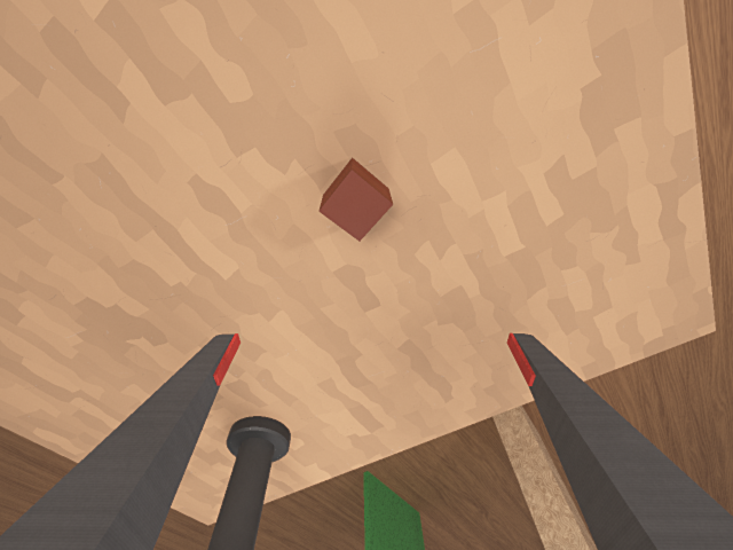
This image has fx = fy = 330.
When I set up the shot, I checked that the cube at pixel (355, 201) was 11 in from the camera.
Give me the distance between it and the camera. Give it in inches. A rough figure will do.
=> 11 in
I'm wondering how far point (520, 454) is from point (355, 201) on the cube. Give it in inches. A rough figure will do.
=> Roughly 65 in
